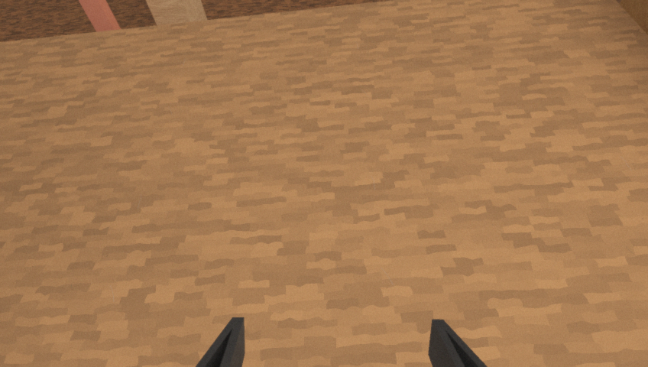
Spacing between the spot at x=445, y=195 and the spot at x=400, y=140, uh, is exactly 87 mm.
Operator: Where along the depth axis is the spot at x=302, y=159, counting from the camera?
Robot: 464 mm from the camera.
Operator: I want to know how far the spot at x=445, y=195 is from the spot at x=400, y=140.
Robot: No need to estimate: it's 87 mm.
